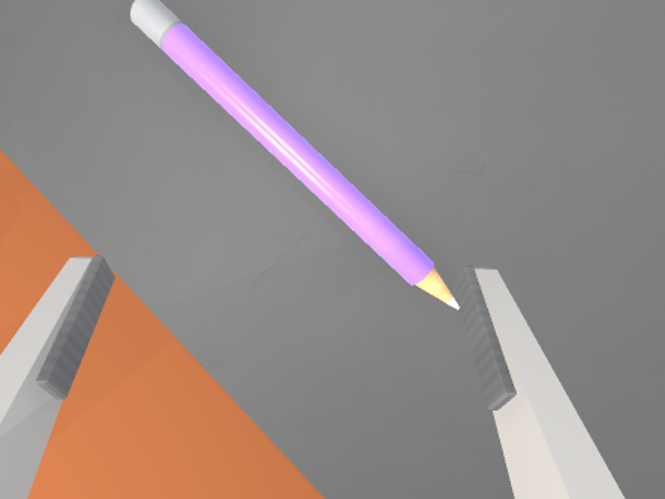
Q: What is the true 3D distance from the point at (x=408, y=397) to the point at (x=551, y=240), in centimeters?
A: 6.9
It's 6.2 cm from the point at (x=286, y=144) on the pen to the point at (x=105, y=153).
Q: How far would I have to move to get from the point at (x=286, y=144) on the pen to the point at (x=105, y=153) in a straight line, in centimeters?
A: 6.2
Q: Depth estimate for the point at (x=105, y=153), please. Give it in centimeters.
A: 11.7
